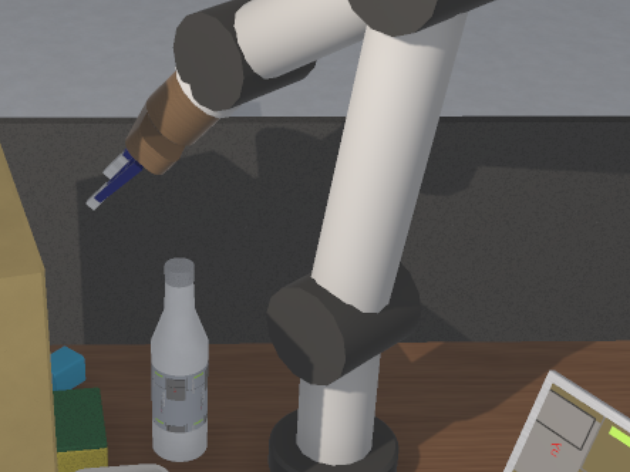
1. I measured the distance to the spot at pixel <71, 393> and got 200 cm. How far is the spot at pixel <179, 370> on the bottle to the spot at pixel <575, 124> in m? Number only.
1.02
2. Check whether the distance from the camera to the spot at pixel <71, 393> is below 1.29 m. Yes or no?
no
